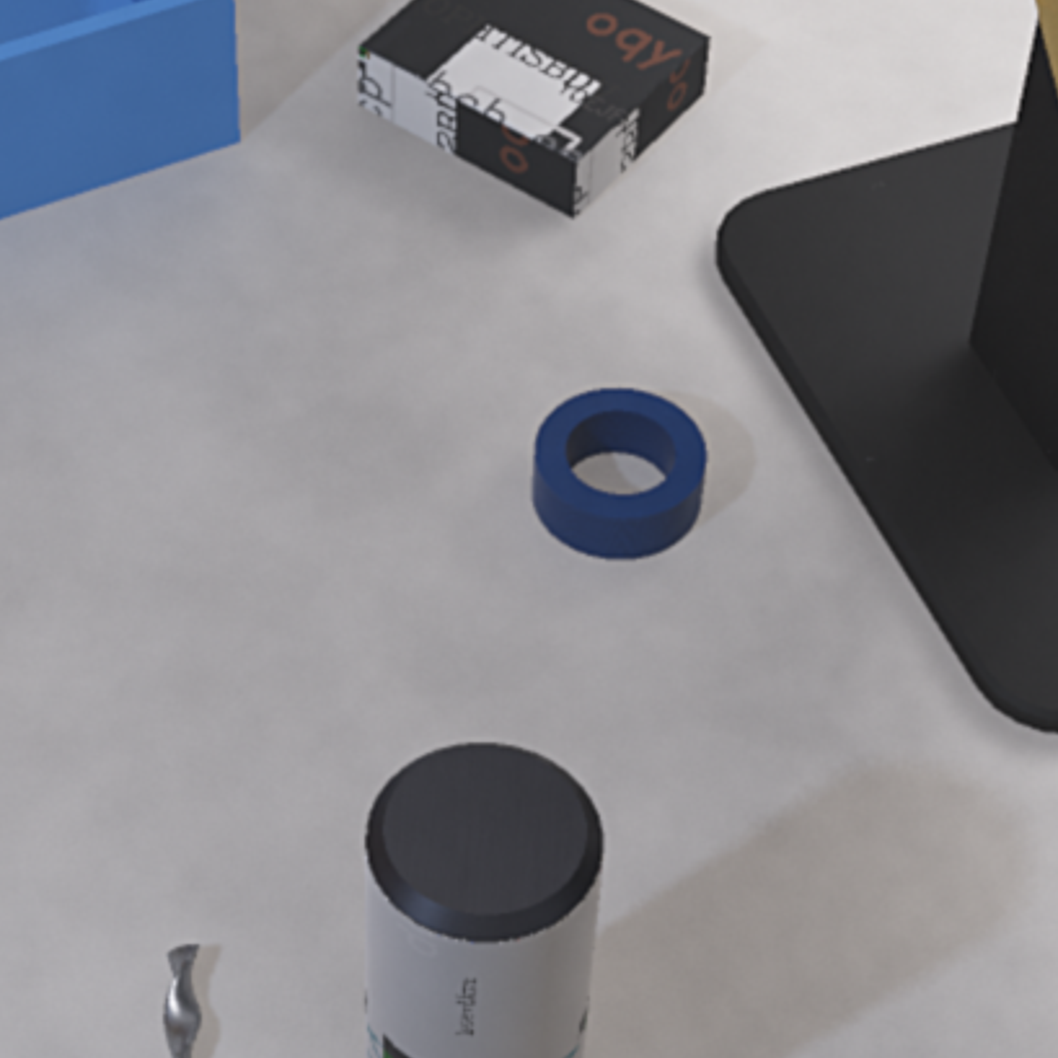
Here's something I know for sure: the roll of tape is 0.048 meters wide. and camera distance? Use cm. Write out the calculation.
True size = 4.8 cm (given)
Opposite edges: (535, 468), (703, 479)
Size in pixels = sqrt((703 - 535)^2 + (479 - 468)^2) = 168 px
Focal length ≈ 3260 px
Depth = focal length * true size / size in pixels = 3260 * 4.8 / 168 = 93.1 cm
